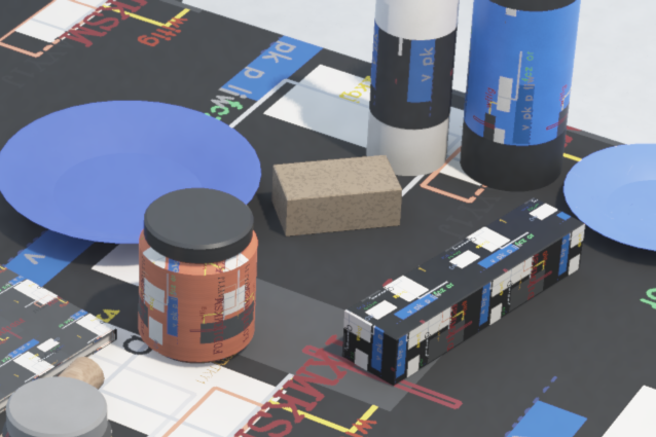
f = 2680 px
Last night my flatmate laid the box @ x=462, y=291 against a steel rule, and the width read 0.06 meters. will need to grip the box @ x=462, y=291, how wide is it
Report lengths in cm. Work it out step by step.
True span ≈ 6.0 cm, as given
No estimate is needed, so the answer is 6.0 cm.
